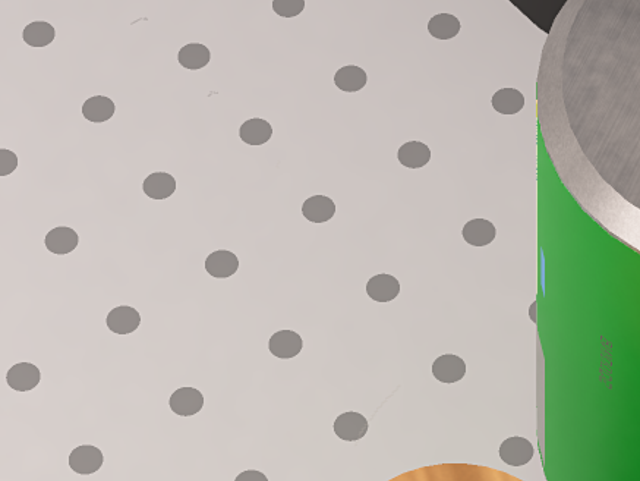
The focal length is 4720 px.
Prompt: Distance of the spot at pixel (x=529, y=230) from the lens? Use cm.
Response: Approximately 87 cm

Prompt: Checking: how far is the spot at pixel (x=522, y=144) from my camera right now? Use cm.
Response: Approximately 88 cm

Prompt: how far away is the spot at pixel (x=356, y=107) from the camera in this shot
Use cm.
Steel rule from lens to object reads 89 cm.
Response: 89 cm

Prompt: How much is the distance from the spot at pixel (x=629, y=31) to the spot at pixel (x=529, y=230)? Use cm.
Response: Approximately 12 cm

